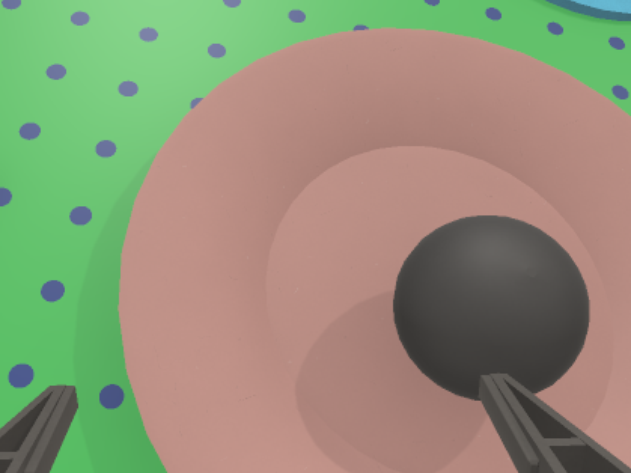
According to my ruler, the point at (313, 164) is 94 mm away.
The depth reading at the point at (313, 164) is 94 mm.
